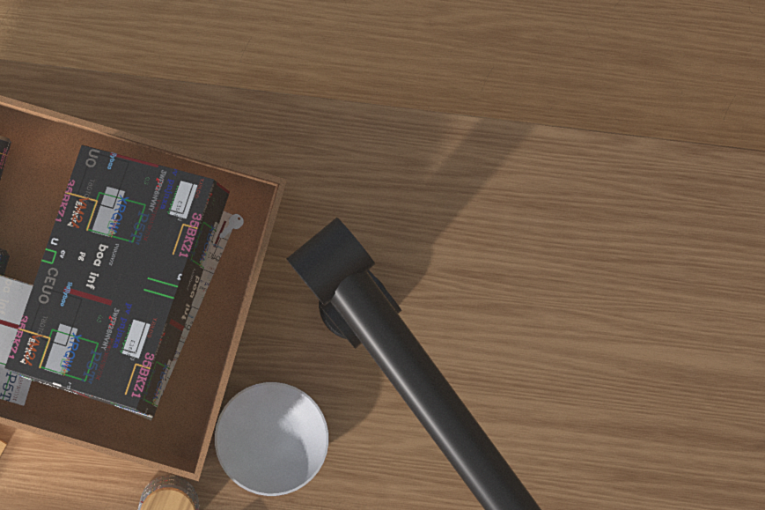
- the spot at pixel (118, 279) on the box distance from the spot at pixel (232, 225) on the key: 0.28 metres
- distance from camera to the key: 3.17 metres
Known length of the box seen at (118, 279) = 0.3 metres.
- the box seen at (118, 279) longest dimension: 0.3 metres
